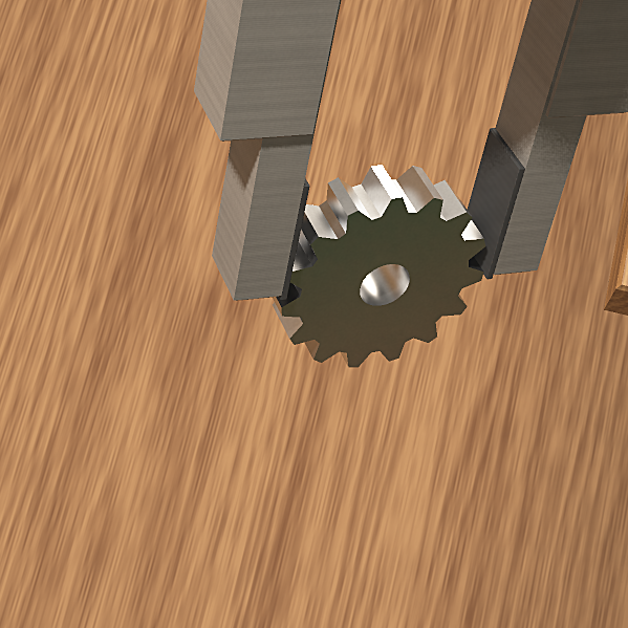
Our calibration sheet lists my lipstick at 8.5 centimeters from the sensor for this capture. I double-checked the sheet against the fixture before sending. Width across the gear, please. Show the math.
Distance from the camera ≈ 44.3 cm
Edges: (278, 314), (470, 215)
Size in the image = √((470 - 278)² + (314 - 215)²) = 216 px
Focal length ≈ 1740 px
Physical size = distance from the camera × size in the image / focal length = 44.3 × 216 / 1740 = 5.5 cm
